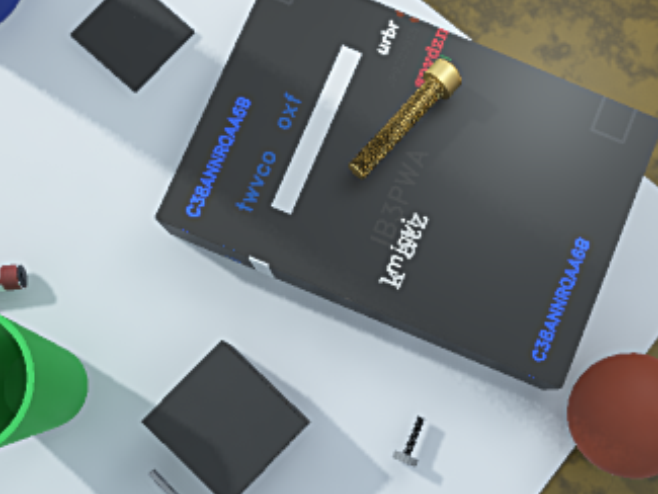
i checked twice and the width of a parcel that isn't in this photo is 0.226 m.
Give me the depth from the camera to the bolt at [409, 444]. about 0.38 m
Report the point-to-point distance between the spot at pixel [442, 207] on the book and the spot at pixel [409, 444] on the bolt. about 0.132 m
